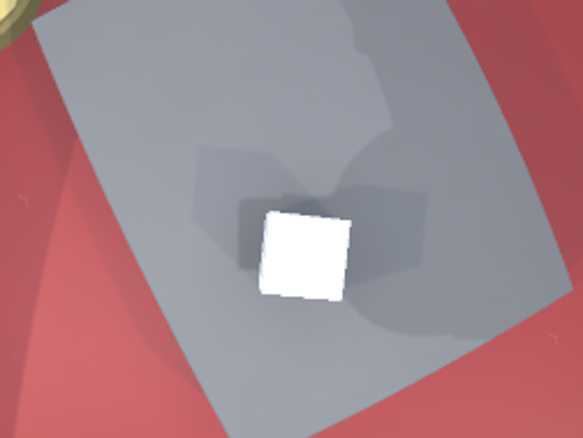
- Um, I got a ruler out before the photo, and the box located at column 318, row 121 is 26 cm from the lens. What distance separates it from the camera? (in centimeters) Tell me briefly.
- The depth of the box located at column 318, row 121 is 26 cm.
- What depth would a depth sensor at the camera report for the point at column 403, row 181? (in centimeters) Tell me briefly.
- The distance between the lens and the point at column 403, row 181 is 26.4 cm.
